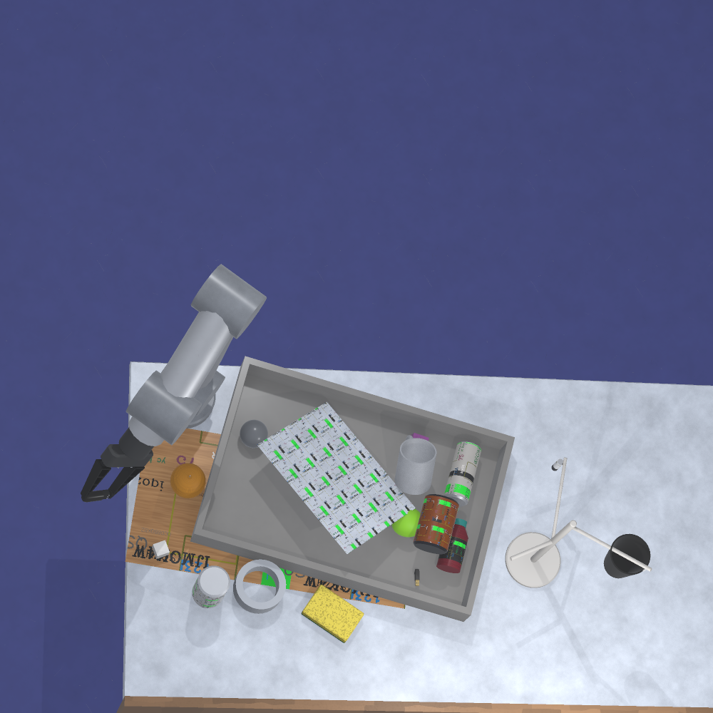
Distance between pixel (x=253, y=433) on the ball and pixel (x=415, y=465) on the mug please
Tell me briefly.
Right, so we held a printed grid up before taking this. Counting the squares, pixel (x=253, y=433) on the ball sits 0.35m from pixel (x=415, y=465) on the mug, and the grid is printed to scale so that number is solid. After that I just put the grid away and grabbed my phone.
Based on your figure, 0.35m.

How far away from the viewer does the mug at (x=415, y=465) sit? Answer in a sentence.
The depth is 5.18m.

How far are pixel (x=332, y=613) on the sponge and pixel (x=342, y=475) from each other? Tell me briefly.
0.29m

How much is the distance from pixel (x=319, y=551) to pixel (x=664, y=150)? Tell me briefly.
Straight line: 1.82m.

